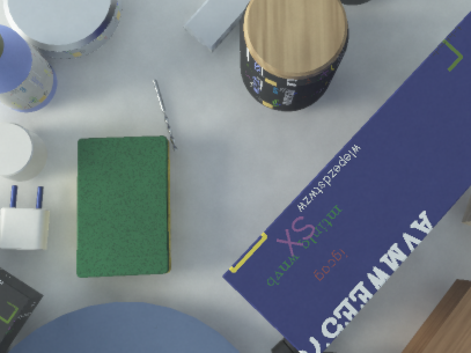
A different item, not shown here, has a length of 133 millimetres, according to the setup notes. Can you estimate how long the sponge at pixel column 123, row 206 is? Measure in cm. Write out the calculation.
Distance from the camera ≈ 66.0 cm
Edges: (123, 137), (123, 274)
Apparent size = 274 - 137 = 137 px
Focal length ≈ 900 px
Real size = distance from the camera × apparent size / focal length = 66.0 × 137 / 900 = 10.0 cm
